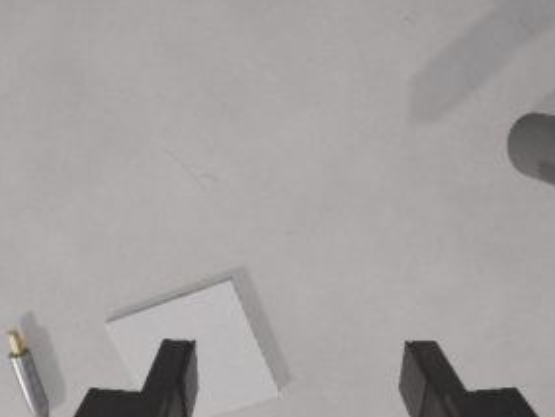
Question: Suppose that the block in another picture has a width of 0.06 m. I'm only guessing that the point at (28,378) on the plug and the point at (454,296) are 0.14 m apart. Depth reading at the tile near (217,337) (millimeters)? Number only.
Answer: 206

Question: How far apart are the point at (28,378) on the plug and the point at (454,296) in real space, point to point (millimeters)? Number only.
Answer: 199

